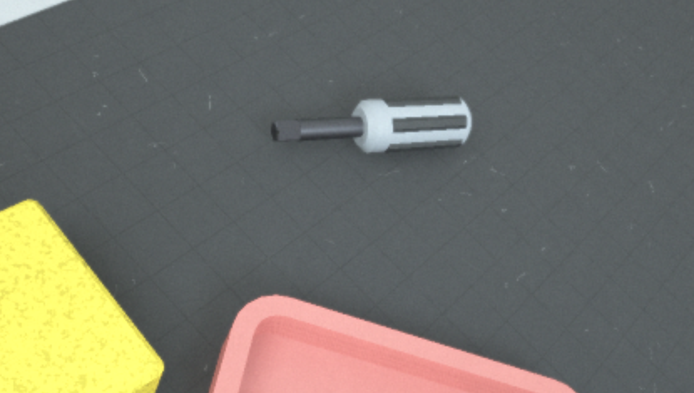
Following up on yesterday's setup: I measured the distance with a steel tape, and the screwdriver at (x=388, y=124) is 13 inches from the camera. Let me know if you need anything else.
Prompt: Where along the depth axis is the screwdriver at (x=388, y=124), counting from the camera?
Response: 13 inches

